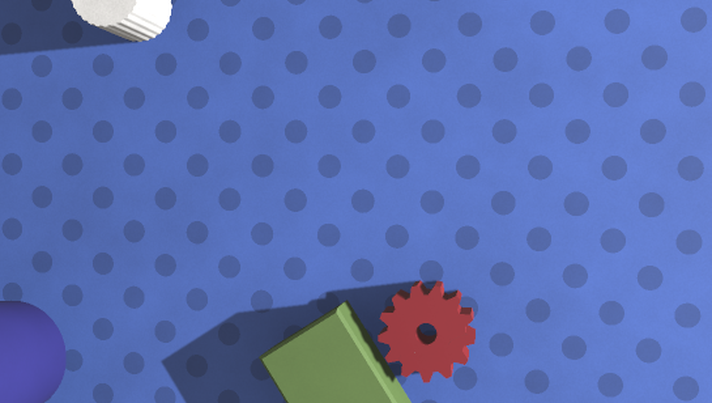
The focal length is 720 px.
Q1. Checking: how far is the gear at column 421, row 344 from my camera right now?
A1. roughly 27.8 cm

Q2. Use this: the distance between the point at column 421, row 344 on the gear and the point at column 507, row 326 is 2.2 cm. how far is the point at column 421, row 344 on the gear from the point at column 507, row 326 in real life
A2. 2.2 cm

